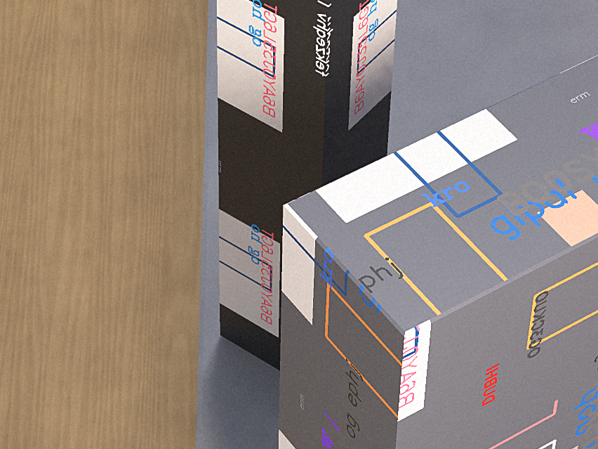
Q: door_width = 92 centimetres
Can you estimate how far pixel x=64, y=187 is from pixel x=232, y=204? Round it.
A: 143 centimetres
